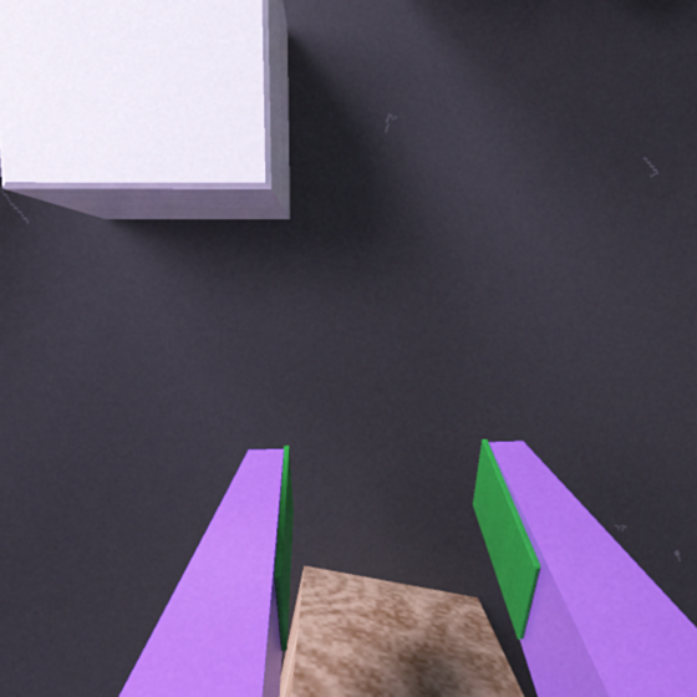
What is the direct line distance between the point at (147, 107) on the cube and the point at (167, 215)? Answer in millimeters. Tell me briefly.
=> That's roughly 40 mm.
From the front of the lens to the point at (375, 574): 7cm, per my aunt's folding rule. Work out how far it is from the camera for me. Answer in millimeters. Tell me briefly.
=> The camera is 70 mm from the point at (375, 574).
